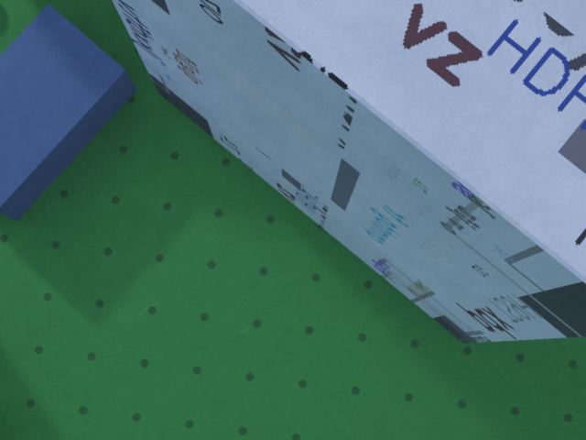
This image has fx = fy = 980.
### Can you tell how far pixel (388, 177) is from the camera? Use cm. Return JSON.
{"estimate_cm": 24.2}

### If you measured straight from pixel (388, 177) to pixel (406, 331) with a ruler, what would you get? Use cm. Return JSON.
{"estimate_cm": 17.4}

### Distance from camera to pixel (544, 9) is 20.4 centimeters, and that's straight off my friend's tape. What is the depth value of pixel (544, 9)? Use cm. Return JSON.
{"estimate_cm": 20.4}

